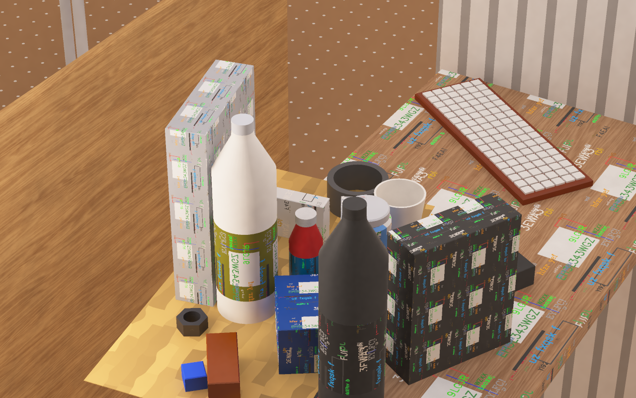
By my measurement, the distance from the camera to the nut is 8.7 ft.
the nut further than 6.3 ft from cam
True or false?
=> true
